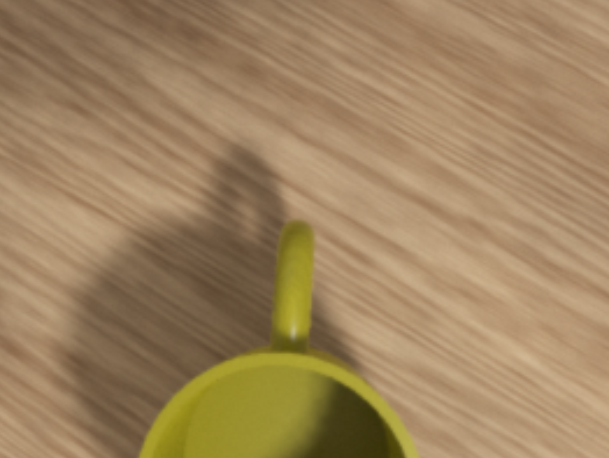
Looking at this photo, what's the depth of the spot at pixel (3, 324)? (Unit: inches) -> 12.6 in, roughly.
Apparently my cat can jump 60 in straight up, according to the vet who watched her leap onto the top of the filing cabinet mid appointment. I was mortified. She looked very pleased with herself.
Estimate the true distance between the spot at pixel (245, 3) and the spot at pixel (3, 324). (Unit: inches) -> That's roughly 5.4 in.
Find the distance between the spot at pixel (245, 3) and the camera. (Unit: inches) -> I'd estimate 13 in.
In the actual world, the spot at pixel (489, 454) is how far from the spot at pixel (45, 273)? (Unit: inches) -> 6.1 in or so.
